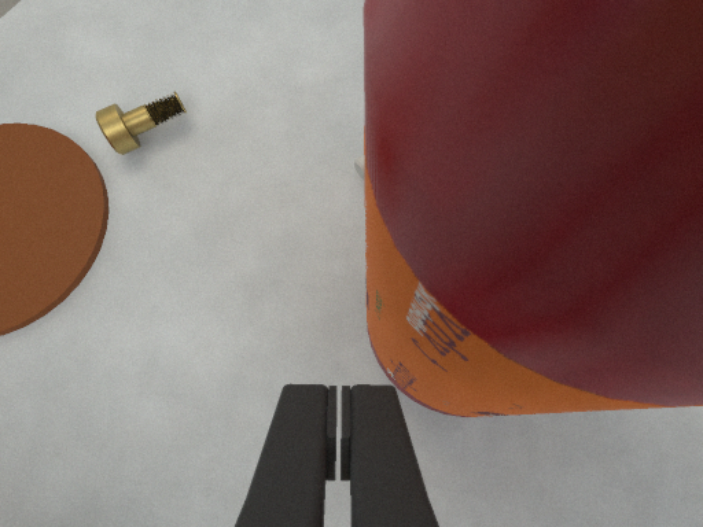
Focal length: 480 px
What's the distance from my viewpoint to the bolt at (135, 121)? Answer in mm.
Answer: 194 mm
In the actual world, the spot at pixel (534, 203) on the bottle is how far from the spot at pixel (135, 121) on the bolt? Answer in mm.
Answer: 196 mm
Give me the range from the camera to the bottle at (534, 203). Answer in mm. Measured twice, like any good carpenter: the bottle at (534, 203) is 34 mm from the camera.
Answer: 34 mm
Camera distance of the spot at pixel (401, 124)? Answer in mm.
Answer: 41 mm
